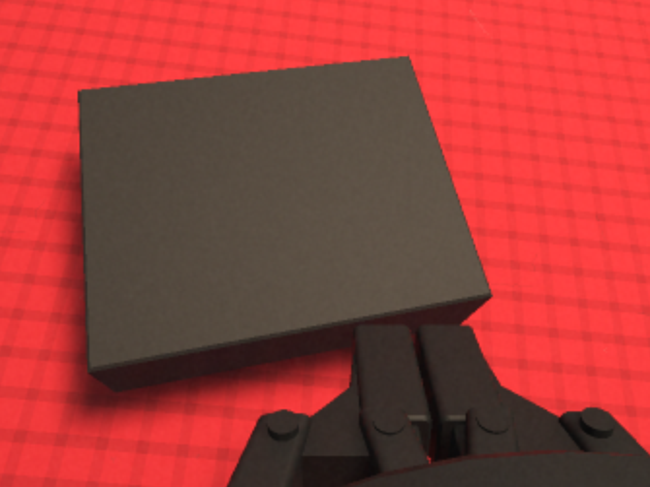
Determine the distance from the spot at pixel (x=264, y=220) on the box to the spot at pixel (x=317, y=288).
roughly 2.3 centimeters
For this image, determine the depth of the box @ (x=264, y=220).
roughly 15 centimeters
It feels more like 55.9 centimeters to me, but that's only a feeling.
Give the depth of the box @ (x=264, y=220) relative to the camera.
roughly 15 centimeters
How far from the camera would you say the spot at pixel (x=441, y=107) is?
roughly 20.6 centimeters
